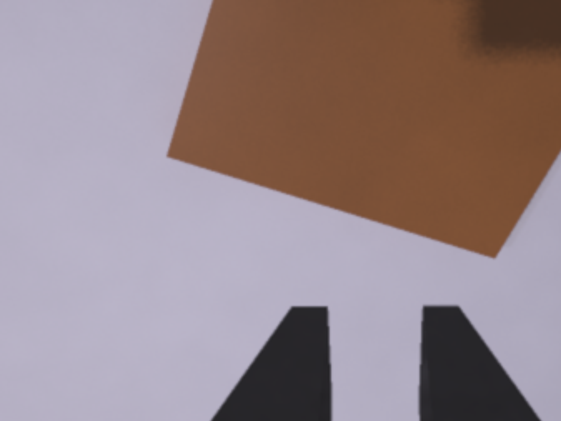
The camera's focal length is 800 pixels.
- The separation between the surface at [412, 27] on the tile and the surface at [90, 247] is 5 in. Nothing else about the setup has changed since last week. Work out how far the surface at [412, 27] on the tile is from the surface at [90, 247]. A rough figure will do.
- 5 in
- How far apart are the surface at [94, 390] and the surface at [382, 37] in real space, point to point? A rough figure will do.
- roughly 7 in
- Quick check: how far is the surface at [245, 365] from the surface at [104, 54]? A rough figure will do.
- roughly 5 in
